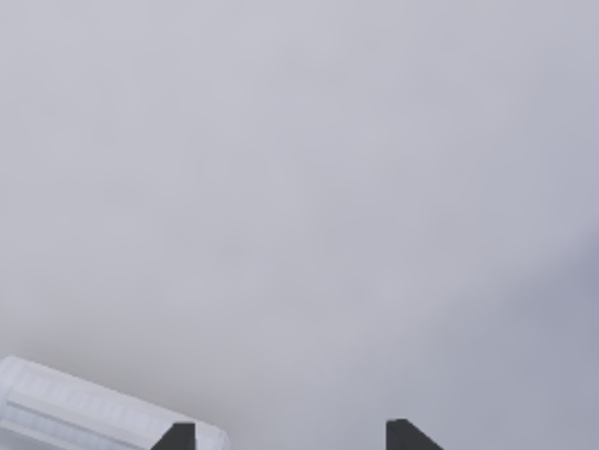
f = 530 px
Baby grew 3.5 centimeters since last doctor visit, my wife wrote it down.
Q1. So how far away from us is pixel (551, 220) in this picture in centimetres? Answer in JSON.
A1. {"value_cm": 17.7}

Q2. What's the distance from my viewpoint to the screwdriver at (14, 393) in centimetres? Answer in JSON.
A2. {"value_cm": 14.3}

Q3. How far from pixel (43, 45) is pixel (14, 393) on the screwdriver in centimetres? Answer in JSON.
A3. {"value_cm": 10.4}

